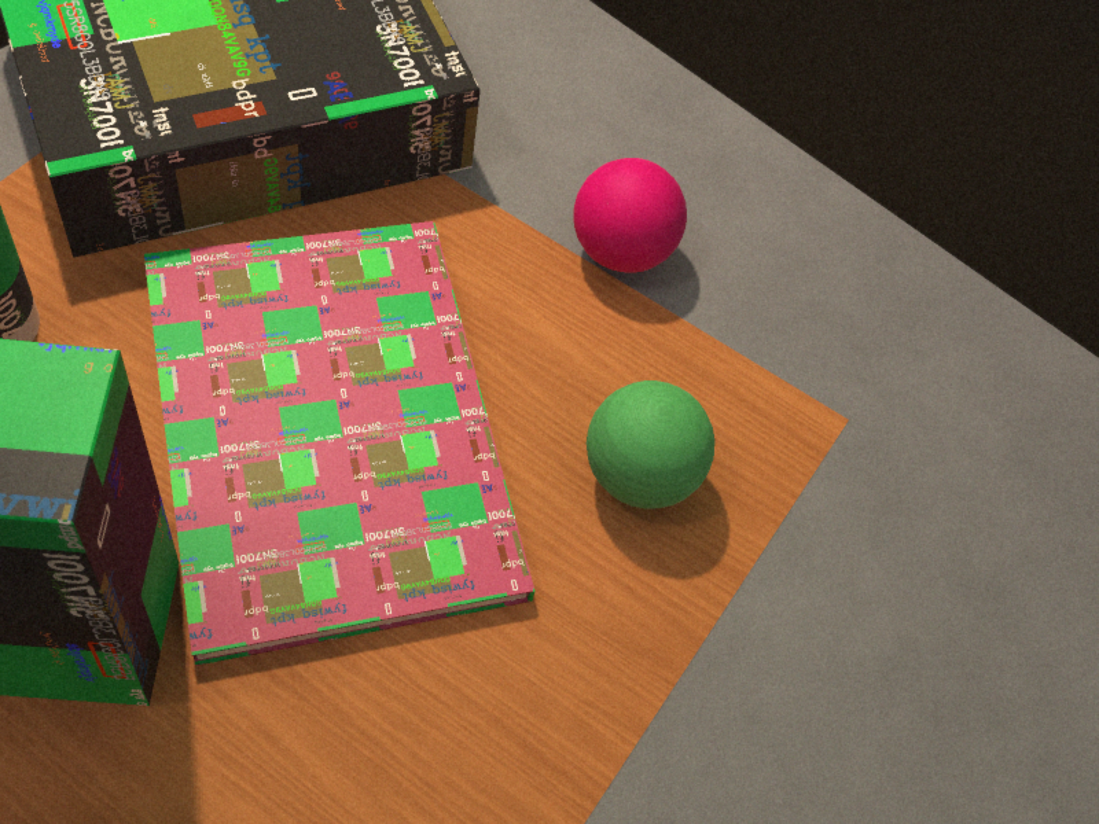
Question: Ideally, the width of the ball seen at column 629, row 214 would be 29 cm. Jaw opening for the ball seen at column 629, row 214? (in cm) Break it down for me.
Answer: Depth: about 61.1 cm
Edges: (573, 215), (686, 215)
Apparent size = 686 - 573 = 113 px
Focal length: about 1250 px
Real size = depth * apparent size / focal length = 61.1 * 113 / 1250 = 5.5 cm
